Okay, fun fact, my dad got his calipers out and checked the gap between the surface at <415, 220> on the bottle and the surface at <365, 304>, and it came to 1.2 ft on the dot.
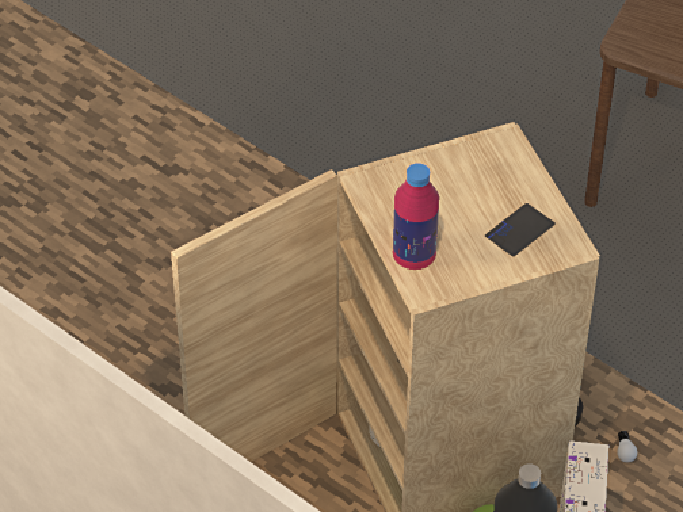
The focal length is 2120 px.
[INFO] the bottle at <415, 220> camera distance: 8 ft
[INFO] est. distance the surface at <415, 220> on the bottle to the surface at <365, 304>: 1.2 ft
